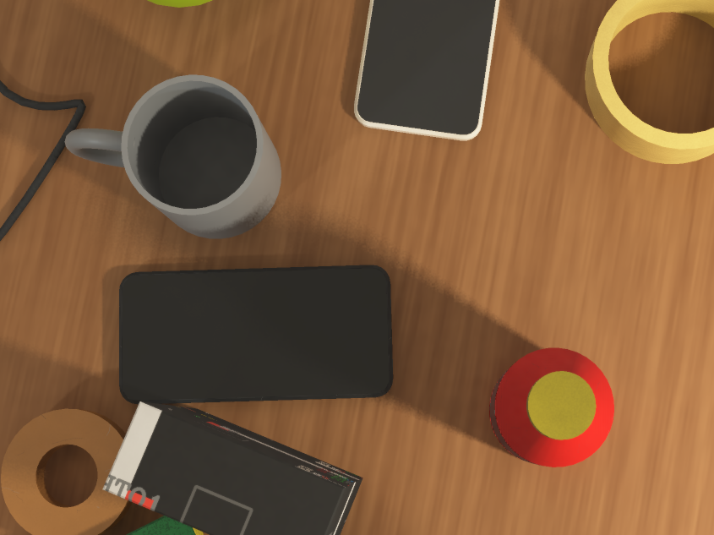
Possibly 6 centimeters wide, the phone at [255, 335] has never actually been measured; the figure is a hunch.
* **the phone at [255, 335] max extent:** 14.3 centimeters
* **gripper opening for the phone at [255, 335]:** 6.9 centimeters
